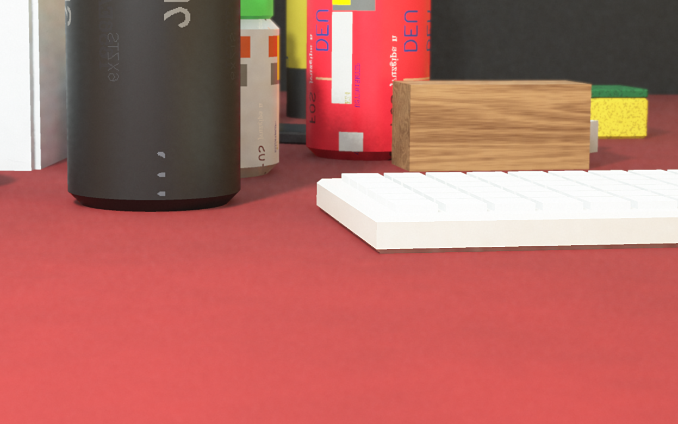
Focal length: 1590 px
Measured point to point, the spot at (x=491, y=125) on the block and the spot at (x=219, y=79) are 22.6cm apart.
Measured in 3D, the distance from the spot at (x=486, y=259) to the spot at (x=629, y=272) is 5.4cm.
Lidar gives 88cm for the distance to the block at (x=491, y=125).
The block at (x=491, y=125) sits 88cm from the camera.
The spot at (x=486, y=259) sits 57.7cm from the camera.
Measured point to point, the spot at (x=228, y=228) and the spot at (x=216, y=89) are 7.8cm apart.
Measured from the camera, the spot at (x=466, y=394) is 37.6cm away.
